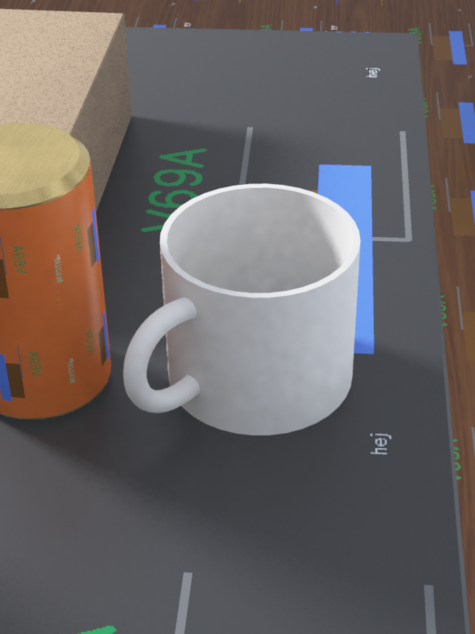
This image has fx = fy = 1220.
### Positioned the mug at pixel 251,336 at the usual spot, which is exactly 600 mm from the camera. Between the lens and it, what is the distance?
600 mm.

